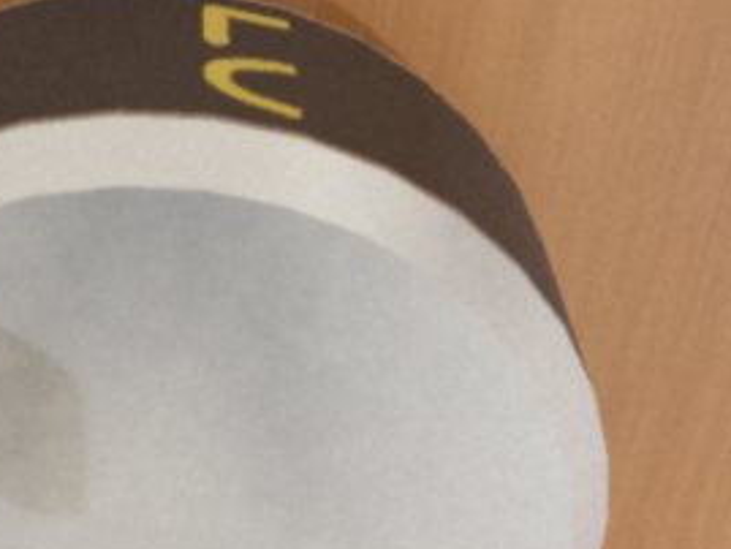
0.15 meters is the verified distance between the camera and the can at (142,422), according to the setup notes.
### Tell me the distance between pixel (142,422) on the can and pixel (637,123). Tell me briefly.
0.061 meters

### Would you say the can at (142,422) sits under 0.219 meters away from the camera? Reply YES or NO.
YES

